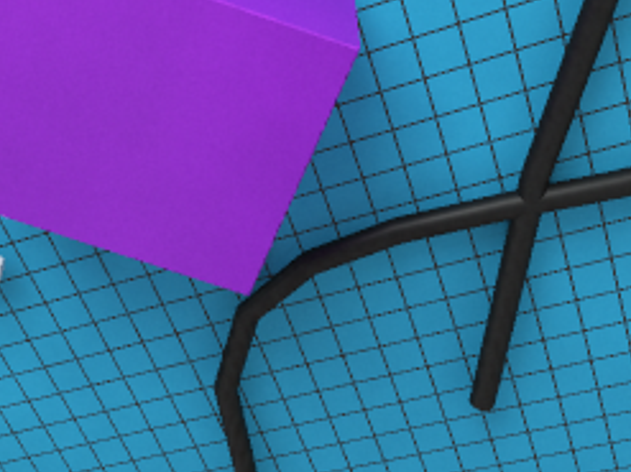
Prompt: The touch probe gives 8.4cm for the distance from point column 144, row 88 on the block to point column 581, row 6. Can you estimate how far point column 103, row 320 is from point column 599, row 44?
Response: Approx. 12.2cm.

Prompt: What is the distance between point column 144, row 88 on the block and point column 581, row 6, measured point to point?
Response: 8.4cm.

